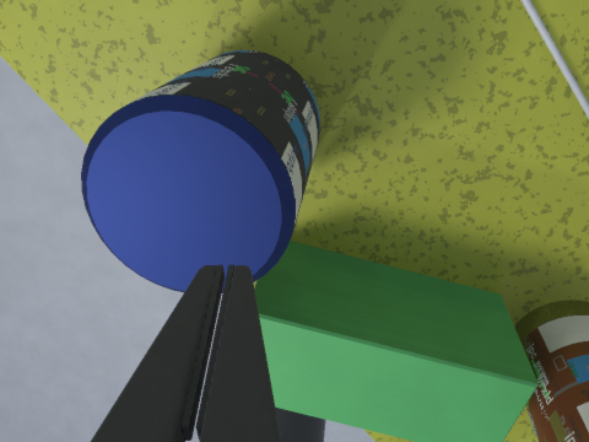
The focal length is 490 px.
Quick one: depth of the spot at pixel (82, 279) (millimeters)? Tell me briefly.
The spot at pixel (82, 279) is at a depth of 1131 millimetres.
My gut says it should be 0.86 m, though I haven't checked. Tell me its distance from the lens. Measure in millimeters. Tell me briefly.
The camera sees the spot at pixel (82, 279) at a depth of 1131 millimetres.
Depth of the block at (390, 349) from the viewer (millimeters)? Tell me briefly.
In camera coordinates, the block at (390, 349) has a depth of 225 millimetres.
